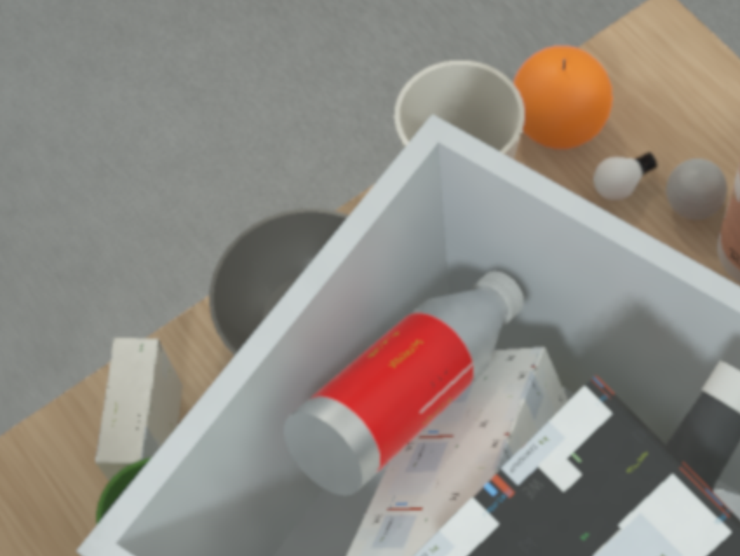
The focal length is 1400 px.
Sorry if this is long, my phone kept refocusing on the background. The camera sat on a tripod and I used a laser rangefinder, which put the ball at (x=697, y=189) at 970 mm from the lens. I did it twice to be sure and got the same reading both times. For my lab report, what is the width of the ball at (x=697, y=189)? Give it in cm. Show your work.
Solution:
Distance ≈ 97.0 cm (as stated)
Edges: (675, 210), (718, 167)
Apparent span = √((718 − 675)² + (210 − 167)²) = 61 px
Real span = distance × apparent span ÷ focal length = 97.0 × 61 ÷ 1400 = 4.2 cm
